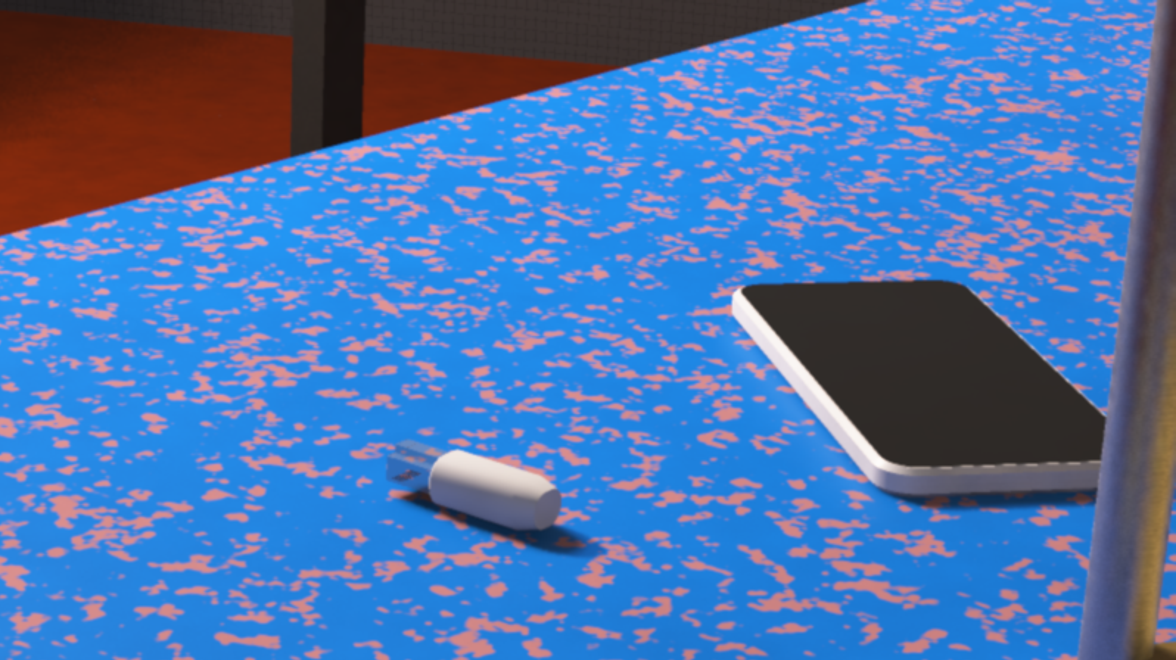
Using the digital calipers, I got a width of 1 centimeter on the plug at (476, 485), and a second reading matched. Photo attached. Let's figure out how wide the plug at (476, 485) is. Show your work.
Actual size ≈ 1.0 cm (as stated)
No estimate is needed, so the answer is 1.0 cm.
